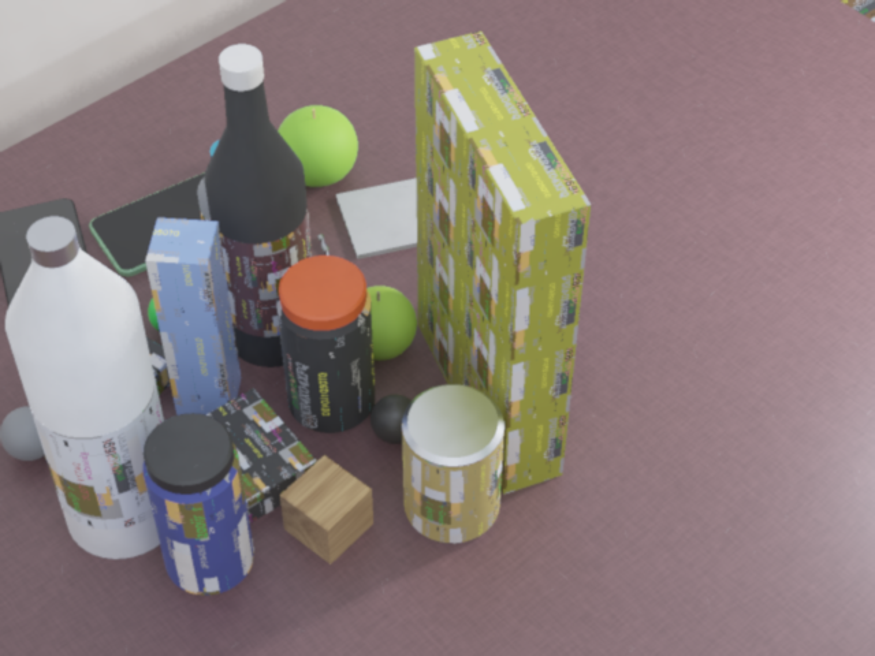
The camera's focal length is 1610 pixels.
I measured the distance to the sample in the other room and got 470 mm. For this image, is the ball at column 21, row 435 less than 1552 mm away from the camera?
yes
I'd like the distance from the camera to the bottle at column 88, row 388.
1062 mm
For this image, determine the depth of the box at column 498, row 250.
1083 mm
